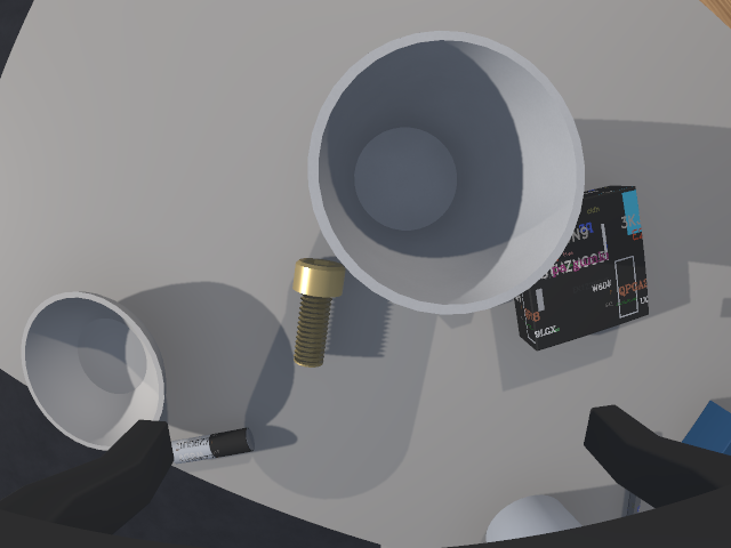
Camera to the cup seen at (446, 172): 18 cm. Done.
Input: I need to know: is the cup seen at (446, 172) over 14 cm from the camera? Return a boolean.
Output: true
